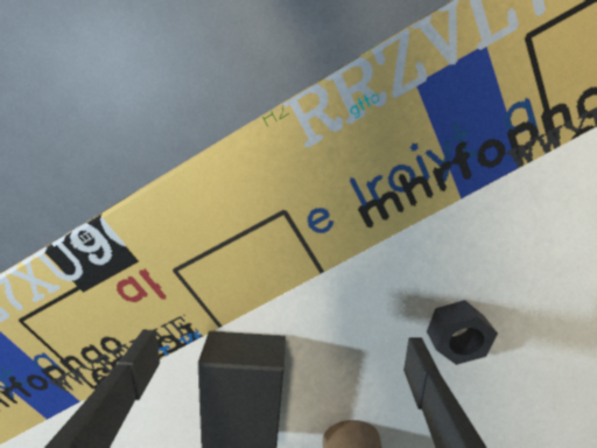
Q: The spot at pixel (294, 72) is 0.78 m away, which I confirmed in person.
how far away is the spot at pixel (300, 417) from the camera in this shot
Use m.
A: 0.25
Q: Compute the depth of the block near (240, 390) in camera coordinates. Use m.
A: 0.199
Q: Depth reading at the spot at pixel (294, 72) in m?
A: 0.78
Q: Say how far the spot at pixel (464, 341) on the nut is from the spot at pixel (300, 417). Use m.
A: 0.13
